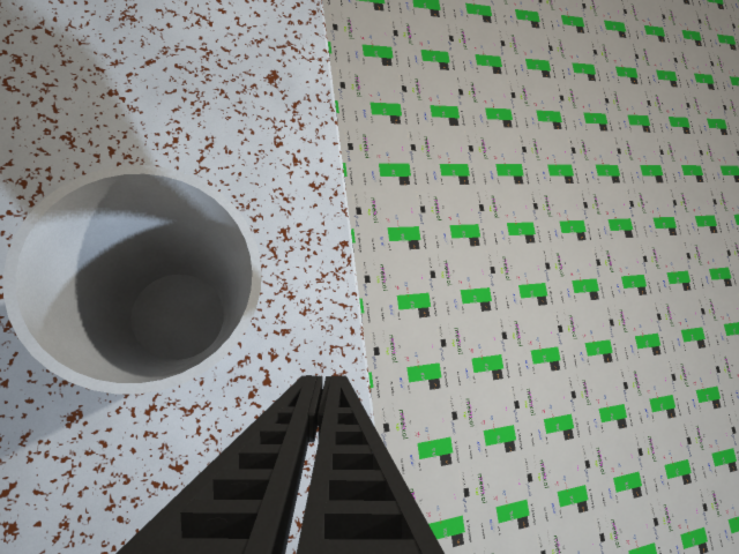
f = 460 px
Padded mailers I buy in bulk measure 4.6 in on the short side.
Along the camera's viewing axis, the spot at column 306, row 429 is 3.9 in out.
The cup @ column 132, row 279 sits 8.4 in from the camera.
